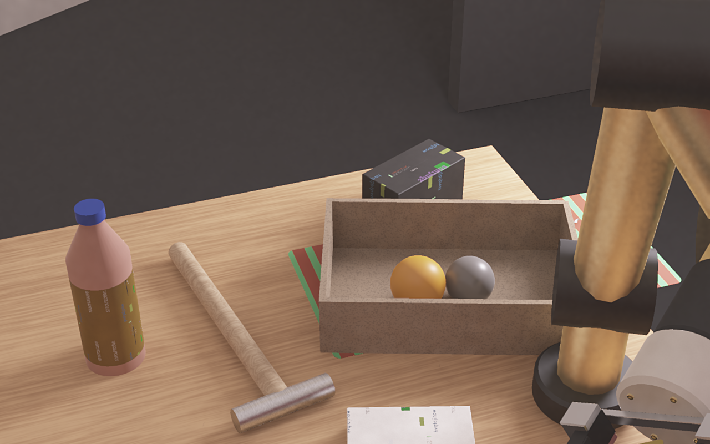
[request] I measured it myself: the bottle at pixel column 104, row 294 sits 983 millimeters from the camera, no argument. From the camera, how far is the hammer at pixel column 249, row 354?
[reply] That's 1035 millimeters.
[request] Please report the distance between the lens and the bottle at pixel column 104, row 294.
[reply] From what you told me, 983 millimeters.
